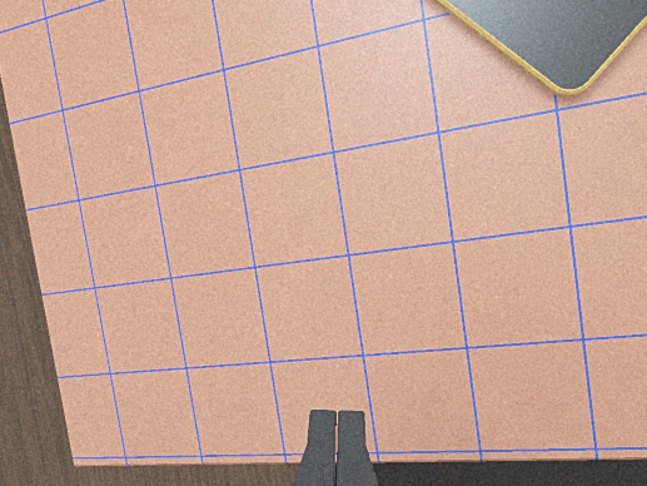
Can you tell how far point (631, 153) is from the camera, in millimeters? 227 millimetres
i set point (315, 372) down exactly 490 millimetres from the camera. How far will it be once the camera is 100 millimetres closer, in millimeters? 390 millimetres
